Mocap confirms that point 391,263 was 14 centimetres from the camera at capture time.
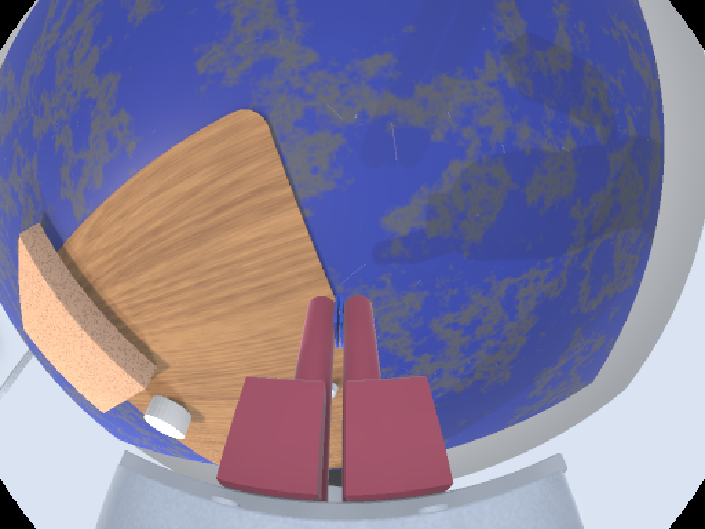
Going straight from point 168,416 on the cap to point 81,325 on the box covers 13.7 centimetres.
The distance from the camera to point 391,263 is 14 centimetres.
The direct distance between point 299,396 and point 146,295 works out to 16.1 centimetres.
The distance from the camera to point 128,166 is 10.2 centimetres.
